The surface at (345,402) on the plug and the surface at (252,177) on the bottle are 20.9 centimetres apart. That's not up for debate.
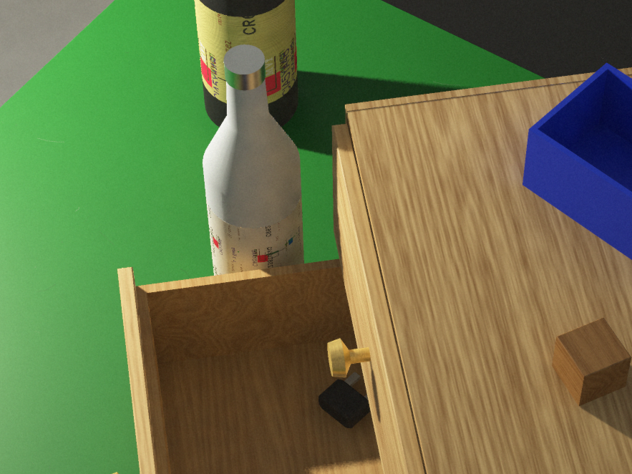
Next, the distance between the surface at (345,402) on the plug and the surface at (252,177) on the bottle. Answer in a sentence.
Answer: The vector from the surface at (345,402) on the plug to the surface at (252,177) on the bottle has a length of 20.9 centimetres.
